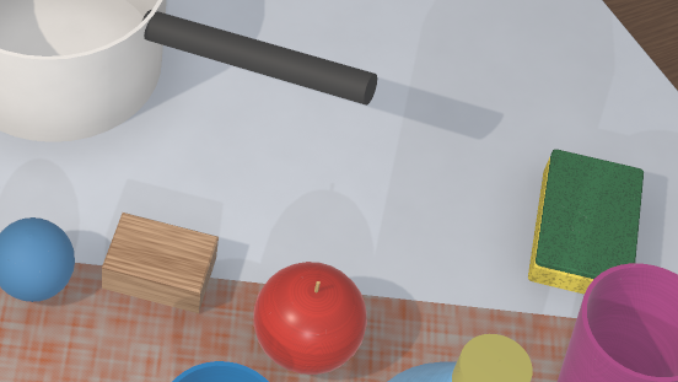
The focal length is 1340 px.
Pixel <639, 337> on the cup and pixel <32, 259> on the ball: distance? Around 399 millimeters
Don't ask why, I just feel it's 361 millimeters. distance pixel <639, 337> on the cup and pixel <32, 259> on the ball Around 399 millimeters
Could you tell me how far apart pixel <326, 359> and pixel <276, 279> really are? Around 61 millimeters
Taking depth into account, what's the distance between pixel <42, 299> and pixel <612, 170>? Around 421 millimeters
